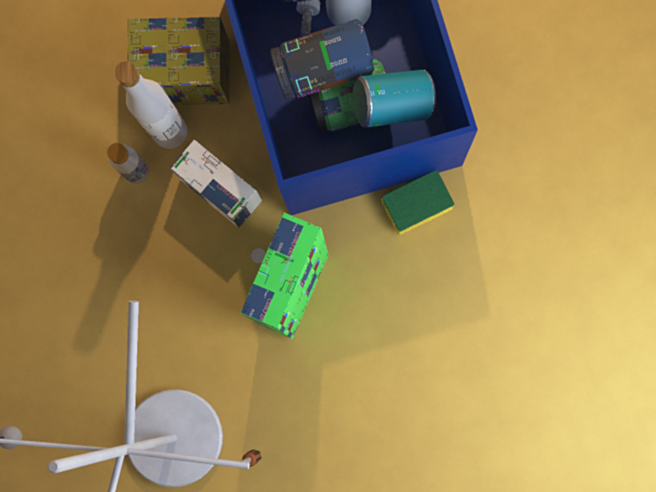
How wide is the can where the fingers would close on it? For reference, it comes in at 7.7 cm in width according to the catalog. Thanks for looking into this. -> 7.7 cm
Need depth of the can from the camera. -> around 117.5 cm
